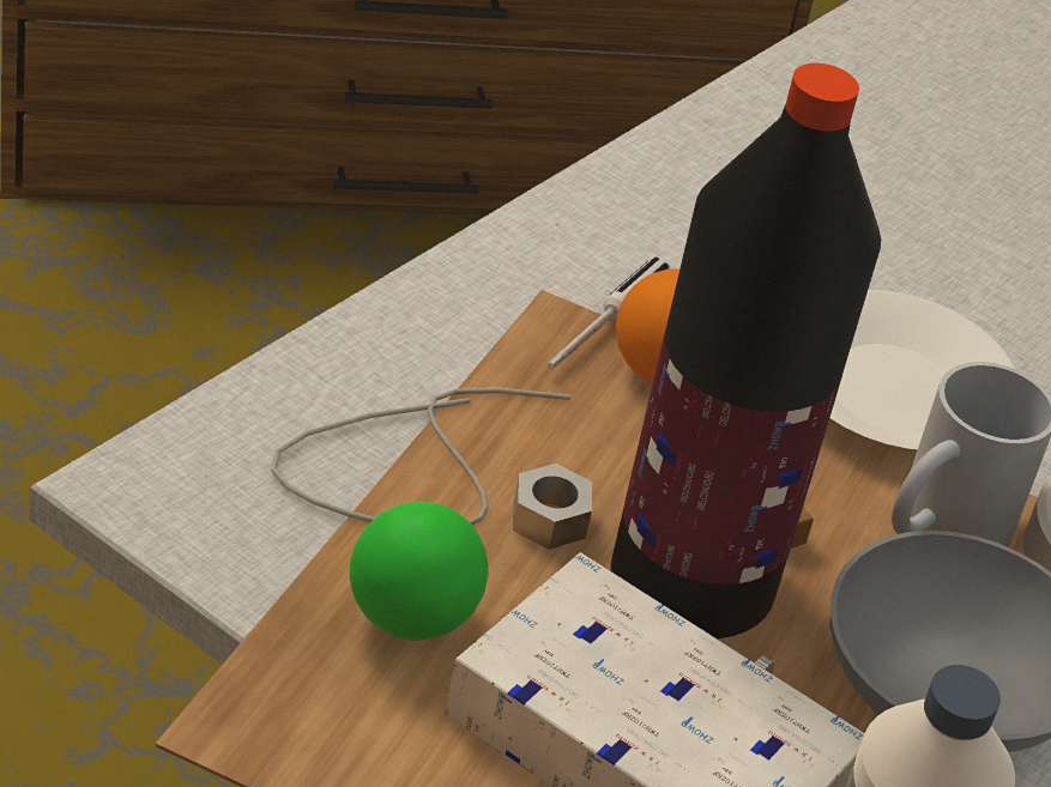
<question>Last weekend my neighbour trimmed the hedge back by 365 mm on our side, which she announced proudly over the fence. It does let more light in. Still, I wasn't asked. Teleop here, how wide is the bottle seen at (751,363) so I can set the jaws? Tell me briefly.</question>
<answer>86 mm wide.</answer>
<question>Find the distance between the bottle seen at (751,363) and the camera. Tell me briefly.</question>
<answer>Estimated at 1056 mm.</answer>
